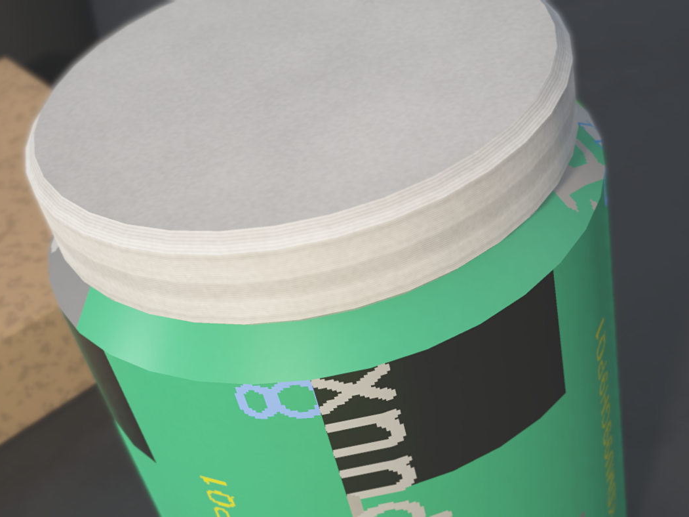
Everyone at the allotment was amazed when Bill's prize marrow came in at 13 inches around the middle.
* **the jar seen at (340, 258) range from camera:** 5 inches
